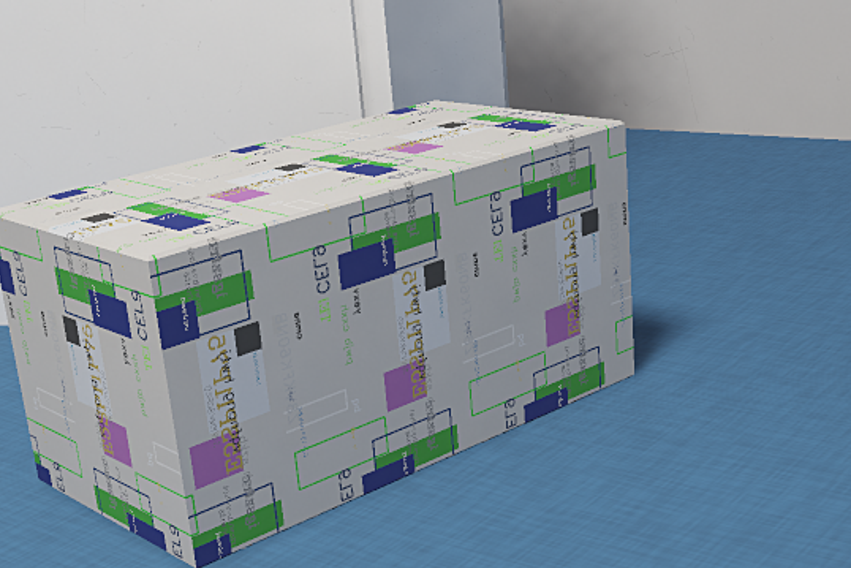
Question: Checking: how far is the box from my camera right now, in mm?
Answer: 300 millimeters

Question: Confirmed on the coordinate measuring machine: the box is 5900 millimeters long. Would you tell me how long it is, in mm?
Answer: That 5900 millimeters doesn't fit this picture. I'd estimate 149 millimeters.

